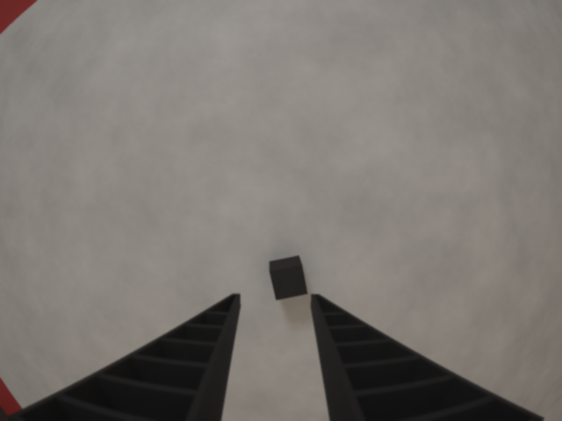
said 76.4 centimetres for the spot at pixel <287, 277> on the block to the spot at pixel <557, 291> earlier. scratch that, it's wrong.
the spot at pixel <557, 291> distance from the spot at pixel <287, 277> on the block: 34.1 centimetres.
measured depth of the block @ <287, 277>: 19.2 centimetres.
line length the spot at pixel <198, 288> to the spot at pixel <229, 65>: 17.1 centimetres.
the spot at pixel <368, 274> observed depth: 21.8 centimetres.
